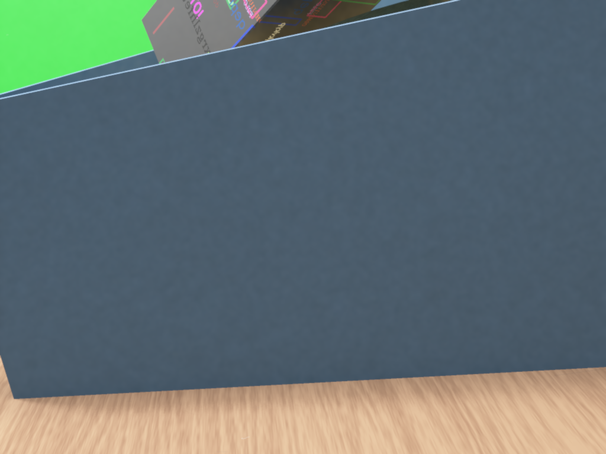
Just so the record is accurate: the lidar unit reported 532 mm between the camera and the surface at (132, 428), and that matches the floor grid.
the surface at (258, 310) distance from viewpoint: 535 mm
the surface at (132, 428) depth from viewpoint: 532 mm
